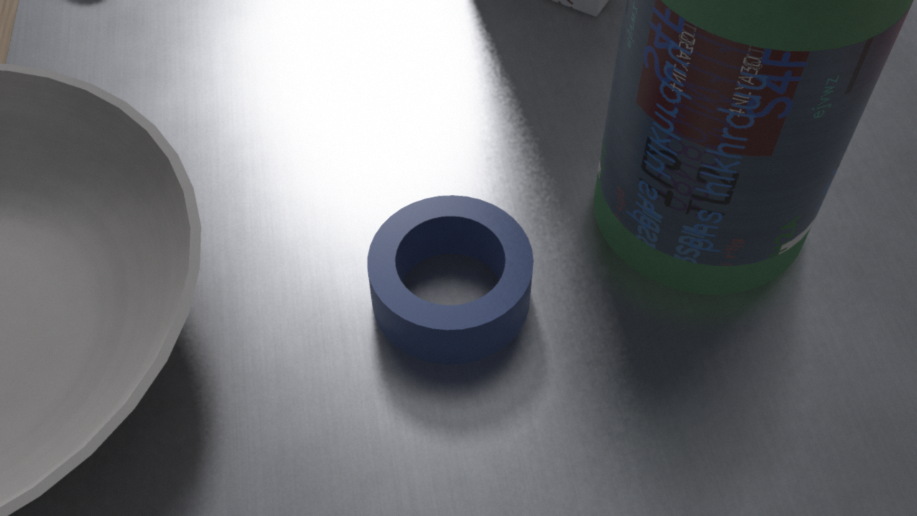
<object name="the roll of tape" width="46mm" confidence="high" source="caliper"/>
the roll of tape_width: 46mm
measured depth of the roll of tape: 309mm
